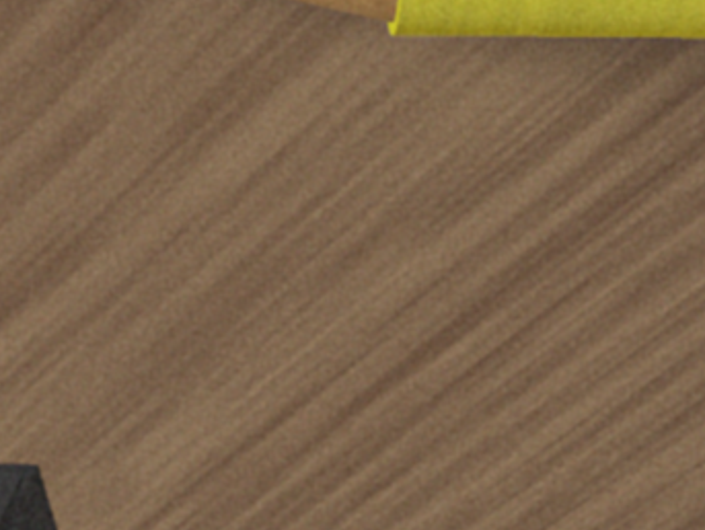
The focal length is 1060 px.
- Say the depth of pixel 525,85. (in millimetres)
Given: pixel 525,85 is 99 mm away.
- 99 mm
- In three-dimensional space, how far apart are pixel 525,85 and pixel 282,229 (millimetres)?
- 27 mm
